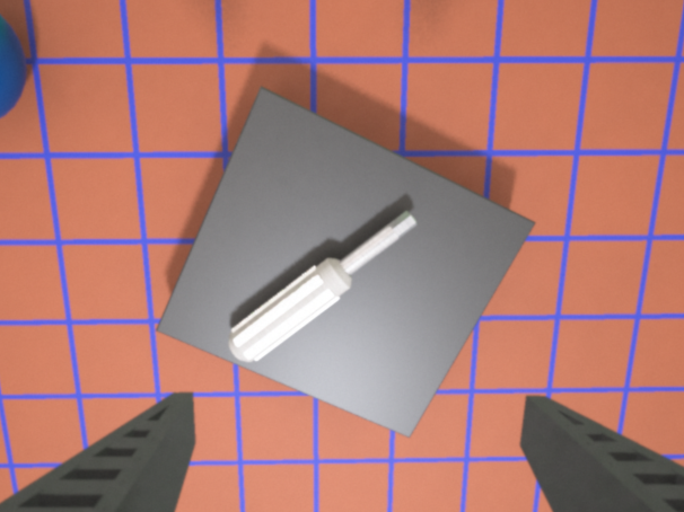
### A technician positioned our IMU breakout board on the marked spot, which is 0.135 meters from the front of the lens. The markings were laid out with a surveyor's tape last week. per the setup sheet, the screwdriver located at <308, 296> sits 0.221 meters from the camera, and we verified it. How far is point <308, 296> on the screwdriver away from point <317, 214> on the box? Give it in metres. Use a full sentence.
The 3D distance between point <308, 296> on the screwdriver and point <317, 214> on the box comes to 0.037 meters.

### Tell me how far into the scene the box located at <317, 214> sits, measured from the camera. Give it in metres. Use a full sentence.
The range from the camera to the box located at <317, 214> is 0.229 meters.

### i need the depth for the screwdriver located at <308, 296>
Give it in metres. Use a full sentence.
The camera is separated from the screwdriver located at <308, 296> by 0.221 meters.

